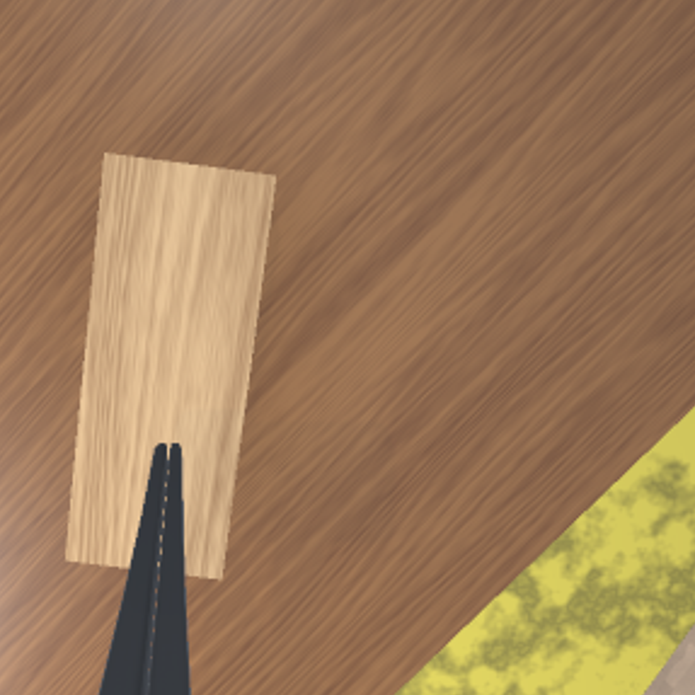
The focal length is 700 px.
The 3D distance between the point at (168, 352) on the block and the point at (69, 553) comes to 58 millimeters.
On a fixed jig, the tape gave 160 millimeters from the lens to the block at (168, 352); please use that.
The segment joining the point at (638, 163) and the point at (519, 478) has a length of 100 millimeters.
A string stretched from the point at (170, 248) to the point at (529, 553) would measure 153 millimeters.
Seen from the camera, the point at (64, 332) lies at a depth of 198 millimeters.
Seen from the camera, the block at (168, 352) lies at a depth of 160 millimeters.
